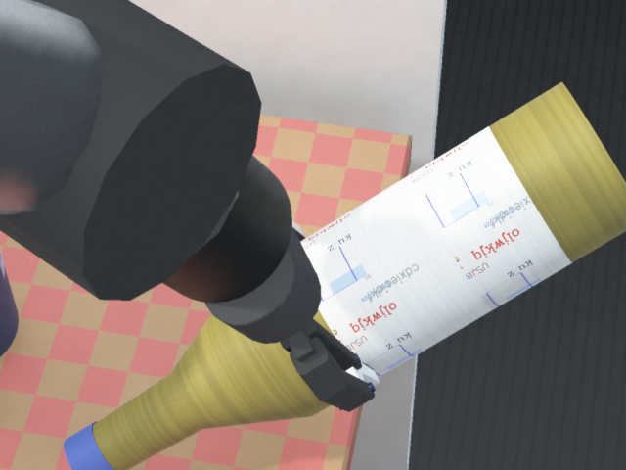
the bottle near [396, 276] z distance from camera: 29 inches.
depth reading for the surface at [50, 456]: 32.8 inches.
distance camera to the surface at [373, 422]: 51.6 inches.
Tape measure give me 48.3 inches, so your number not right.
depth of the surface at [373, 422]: 48.3 inches.
